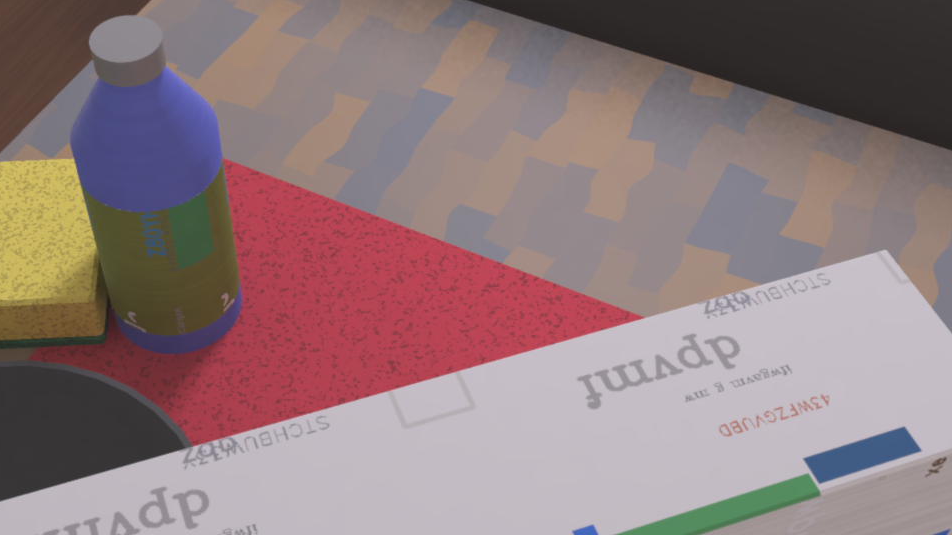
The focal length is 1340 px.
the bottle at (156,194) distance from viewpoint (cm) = 57.8
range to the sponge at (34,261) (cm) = 65.6
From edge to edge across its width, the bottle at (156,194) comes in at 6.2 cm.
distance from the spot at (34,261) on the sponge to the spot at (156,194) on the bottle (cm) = 10.9
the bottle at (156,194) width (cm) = 6.2
